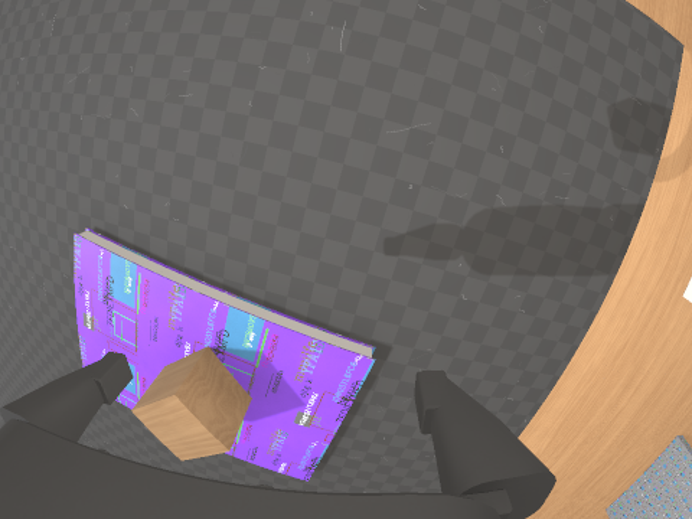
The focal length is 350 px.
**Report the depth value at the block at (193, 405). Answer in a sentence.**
I'd say 187 millimetres.

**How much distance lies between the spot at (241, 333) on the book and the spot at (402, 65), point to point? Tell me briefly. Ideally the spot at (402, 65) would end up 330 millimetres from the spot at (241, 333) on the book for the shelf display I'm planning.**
188 millimetres

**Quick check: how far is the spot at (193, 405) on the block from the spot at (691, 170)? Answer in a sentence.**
It comes to 1358 millimetres.

